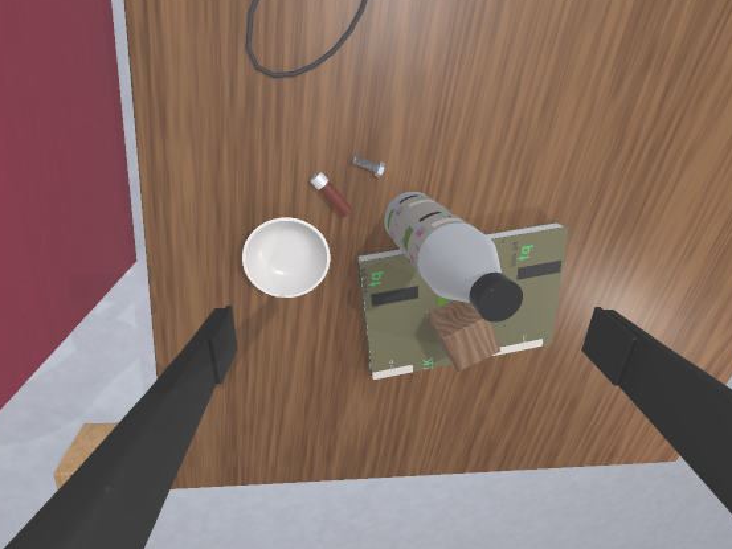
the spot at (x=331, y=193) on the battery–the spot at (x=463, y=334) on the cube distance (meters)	0.199
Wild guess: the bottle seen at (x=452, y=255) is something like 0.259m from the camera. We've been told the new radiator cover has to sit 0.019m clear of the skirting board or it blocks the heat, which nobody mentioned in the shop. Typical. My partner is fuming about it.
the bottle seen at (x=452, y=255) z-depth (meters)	0.269
